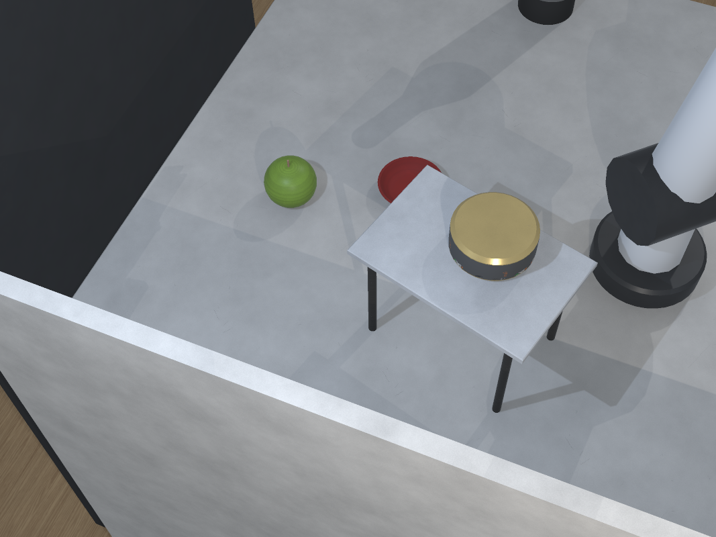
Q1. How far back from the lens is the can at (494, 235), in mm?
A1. 934

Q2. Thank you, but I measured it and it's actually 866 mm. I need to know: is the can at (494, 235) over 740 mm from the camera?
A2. Yes.

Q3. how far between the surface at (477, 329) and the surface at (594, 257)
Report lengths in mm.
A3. 233

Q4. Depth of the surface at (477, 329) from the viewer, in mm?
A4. 852

